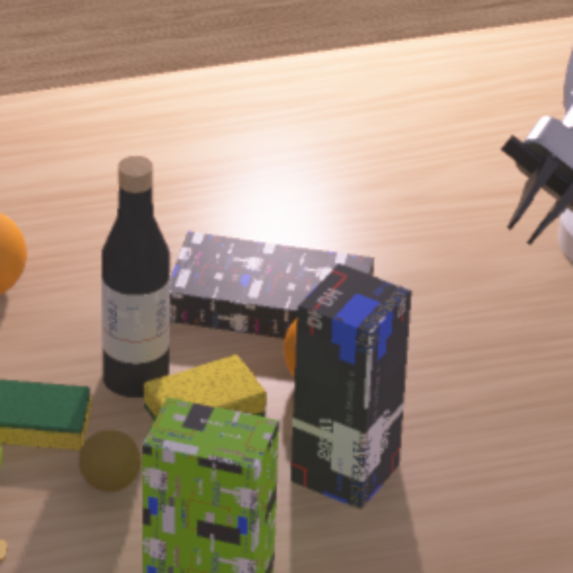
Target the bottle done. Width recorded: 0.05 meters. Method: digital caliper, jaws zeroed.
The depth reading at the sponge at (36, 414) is 2.47 meters.
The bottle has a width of 0.05 meters.
